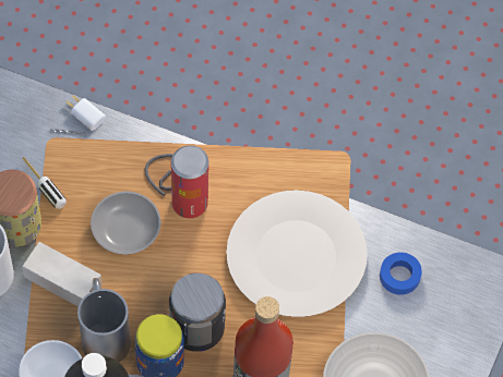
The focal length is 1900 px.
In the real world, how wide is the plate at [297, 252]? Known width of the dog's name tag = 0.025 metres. ~0.2 metres
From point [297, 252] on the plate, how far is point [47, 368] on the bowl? ~0.4 metres
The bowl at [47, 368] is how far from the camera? ~2.7 metres
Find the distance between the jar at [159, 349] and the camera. ~2.59 metres
